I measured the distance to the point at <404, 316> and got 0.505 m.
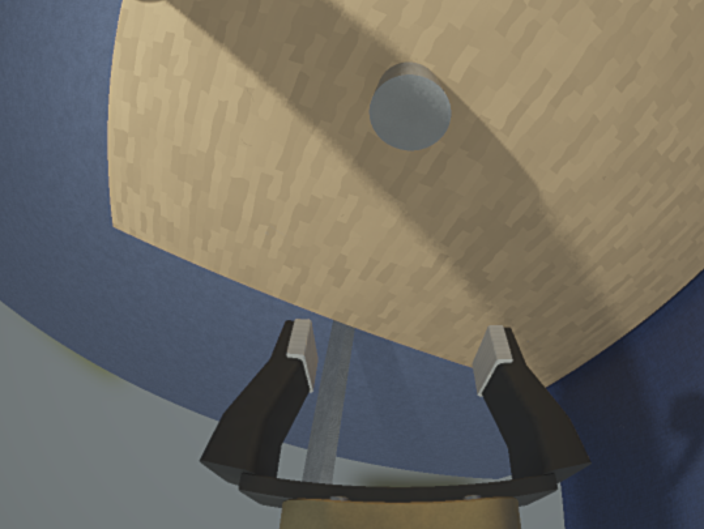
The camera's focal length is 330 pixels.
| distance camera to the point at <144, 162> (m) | 0.372 |
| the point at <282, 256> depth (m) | 0.454 |
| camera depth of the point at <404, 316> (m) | 0.505 |
